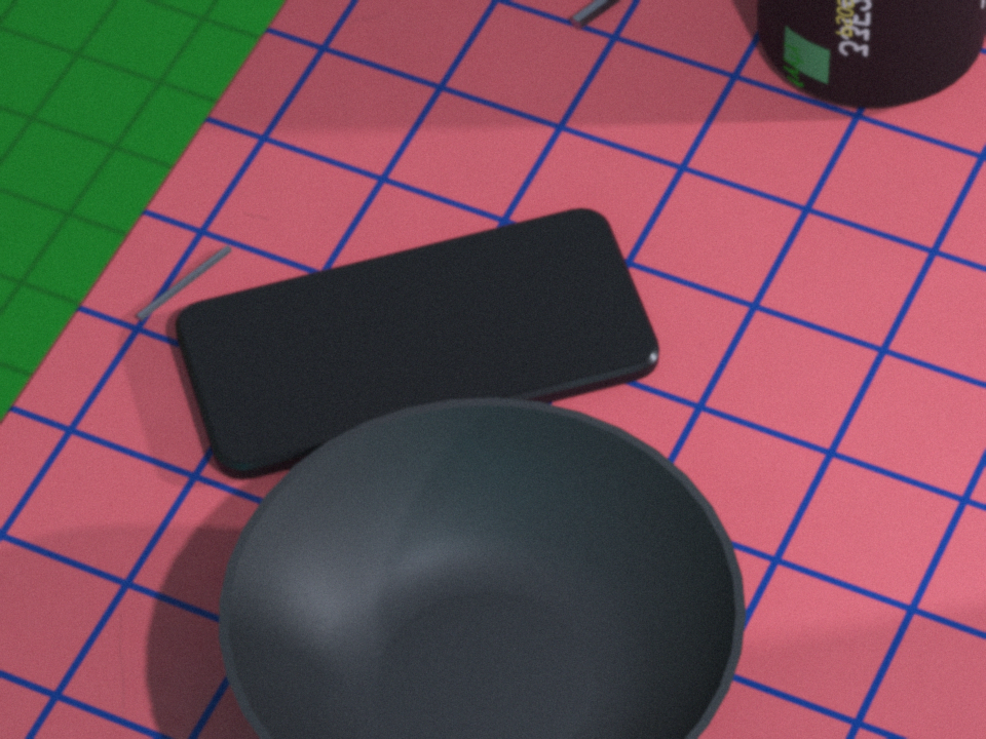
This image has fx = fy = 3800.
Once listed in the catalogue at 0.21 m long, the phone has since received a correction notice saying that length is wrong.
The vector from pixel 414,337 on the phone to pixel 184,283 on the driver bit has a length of 0.08 m.
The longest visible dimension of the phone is 0.15 m.
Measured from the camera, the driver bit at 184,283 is 1.27 m away.
